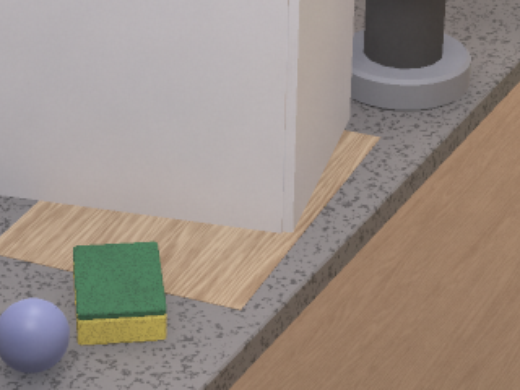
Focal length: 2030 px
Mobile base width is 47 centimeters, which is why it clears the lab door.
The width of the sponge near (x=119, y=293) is 7 centimeters.
